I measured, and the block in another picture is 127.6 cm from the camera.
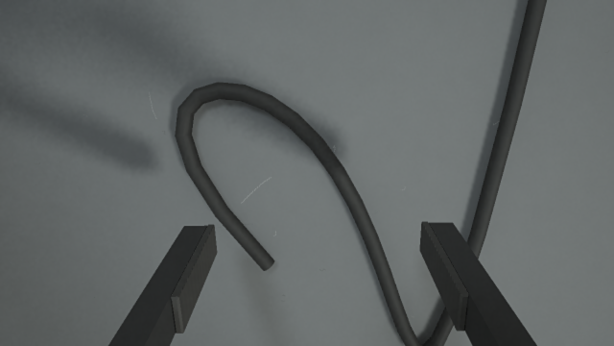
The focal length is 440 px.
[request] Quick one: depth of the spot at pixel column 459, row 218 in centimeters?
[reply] 18.4 cm
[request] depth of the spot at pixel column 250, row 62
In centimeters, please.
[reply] 16.5 cm
